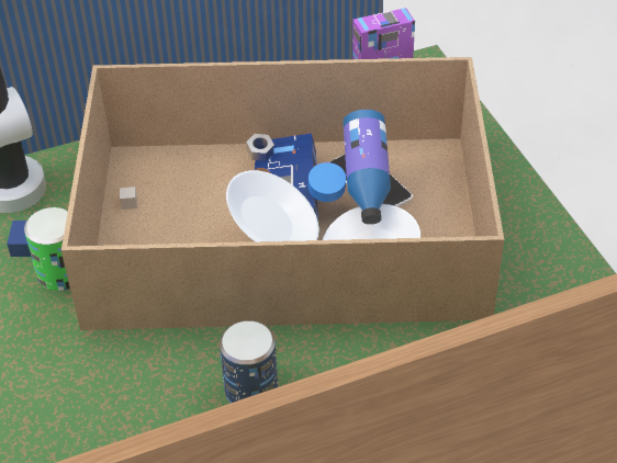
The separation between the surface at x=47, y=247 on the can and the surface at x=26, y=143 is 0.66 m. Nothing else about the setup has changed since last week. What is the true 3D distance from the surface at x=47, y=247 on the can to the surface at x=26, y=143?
0.66 m.
